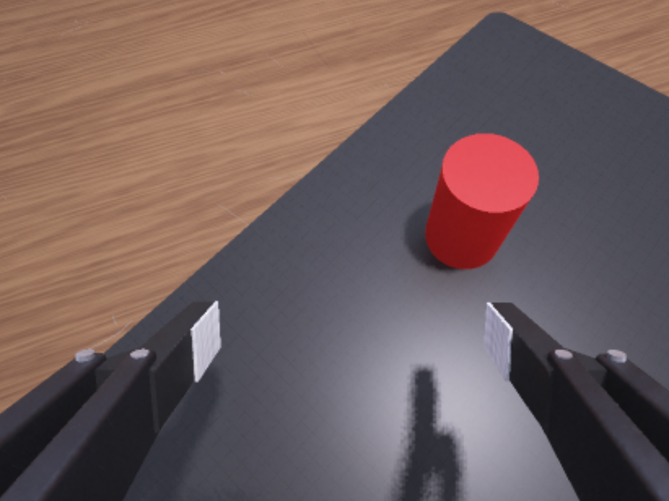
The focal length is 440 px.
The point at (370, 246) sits 29.6 centimeters from the camera.
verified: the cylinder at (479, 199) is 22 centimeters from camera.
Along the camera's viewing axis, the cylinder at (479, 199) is 22 centimeters out.
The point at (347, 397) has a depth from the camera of 25.6 centimeters.
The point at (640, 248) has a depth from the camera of 28.2 centimeters.
